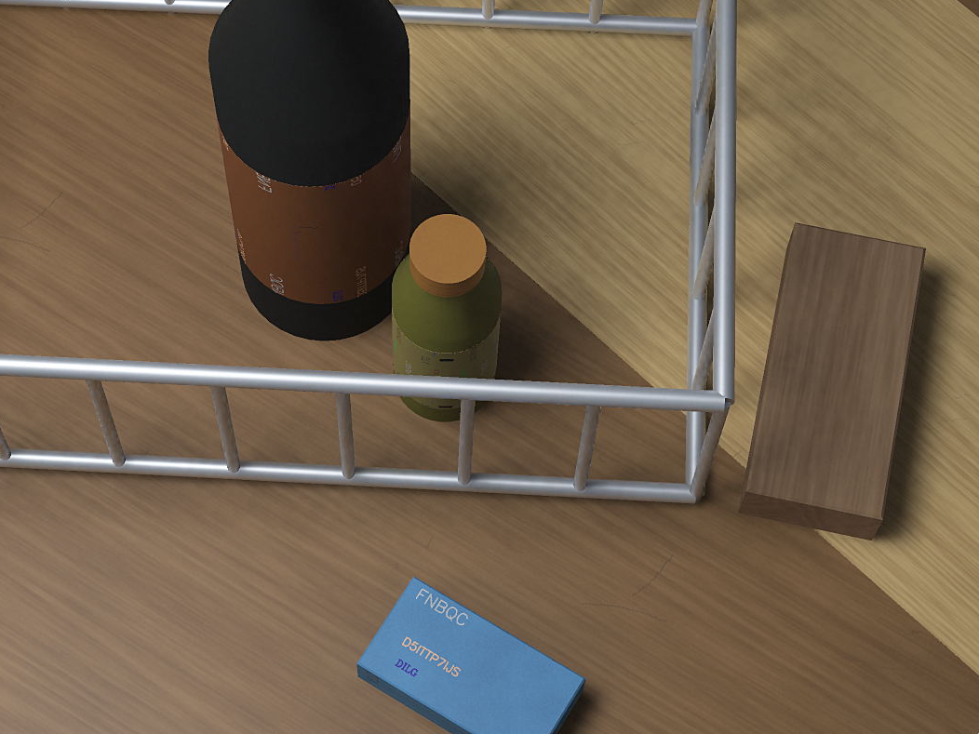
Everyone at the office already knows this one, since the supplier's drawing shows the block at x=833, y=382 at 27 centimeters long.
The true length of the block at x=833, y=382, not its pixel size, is 27 centimeters.
